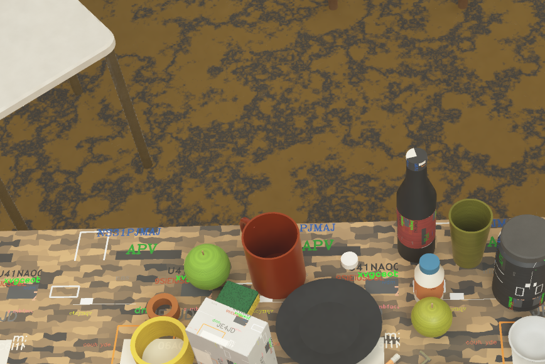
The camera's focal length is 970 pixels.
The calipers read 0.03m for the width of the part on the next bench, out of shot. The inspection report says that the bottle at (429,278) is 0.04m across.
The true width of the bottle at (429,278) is 0.04m.
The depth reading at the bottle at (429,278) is 1.36m.
